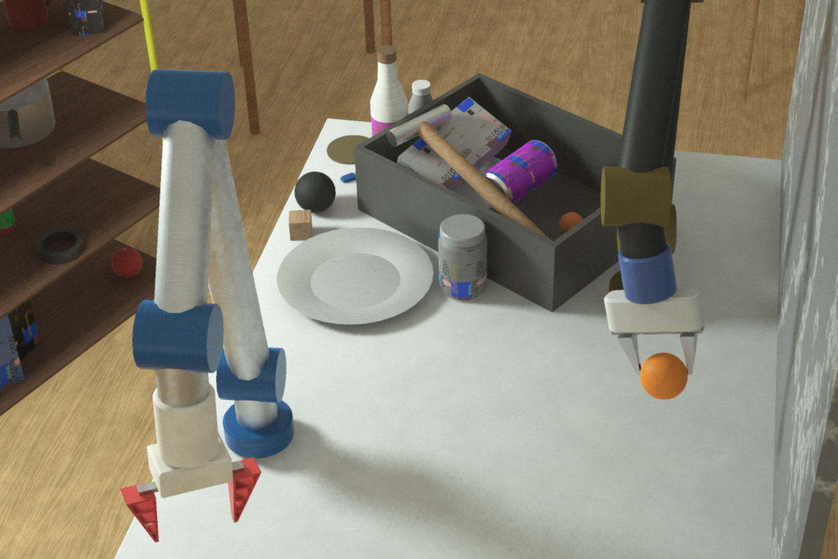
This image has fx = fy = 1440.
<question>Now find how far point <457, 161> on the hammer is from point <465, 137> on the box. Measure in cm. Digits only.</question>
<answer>9</answer>
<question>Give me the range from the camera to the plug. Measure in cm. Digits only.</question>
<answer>240</answer>
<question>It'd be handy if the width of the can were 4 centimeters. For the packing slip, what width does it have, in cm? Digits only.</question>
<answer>6</answer>
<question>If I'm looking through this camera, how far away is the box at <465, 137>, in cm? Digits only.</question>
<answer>228</answer>
